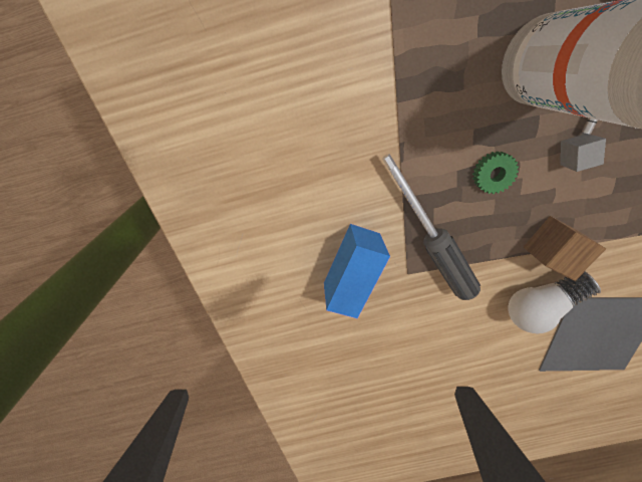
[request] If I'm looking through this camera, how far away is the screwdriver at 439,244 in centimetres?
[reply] 28.3 cm
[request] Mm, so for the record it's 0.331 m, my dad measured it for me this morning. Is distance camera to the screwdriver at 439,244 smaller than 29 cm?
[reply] no
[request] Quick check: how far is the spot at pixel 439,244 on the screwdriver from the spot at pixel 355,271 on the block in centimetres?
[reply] 8.6 cm
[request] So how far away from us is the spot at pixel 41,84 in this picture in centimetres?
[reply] 107.3 cm
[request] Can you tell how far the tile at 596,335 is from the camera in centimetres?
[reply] 43.3 cm
